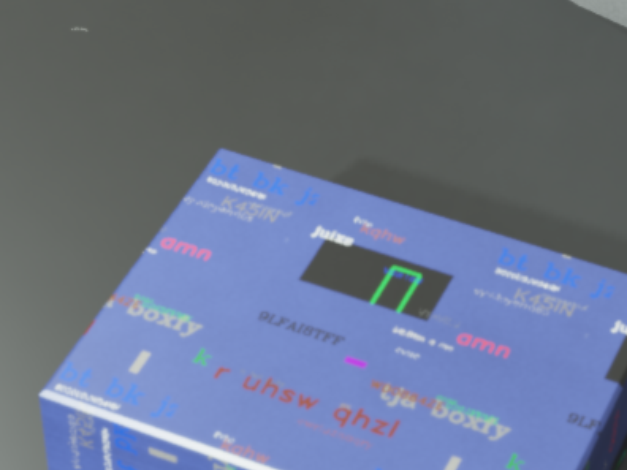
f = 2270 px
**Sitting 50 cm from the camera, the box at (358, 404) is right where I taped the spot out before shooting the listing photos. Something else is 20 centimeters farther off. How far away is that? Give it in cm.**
70 centimeters

